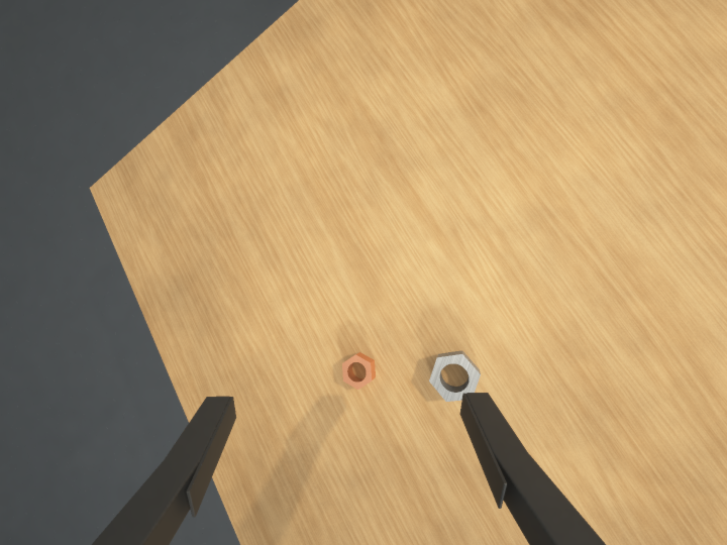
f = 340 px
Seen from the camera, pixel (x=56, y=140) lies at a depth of 135.3 cm.
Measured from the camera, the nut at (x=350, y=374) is 22.3 cm away.
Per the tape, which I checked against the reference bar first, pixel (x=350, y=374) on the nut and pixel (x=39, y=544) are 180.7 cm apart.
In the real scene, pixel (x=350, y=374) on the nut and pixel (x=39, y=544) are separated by 180.7 cm, point to point.
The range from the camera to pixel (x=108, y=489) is 116.6 cm.
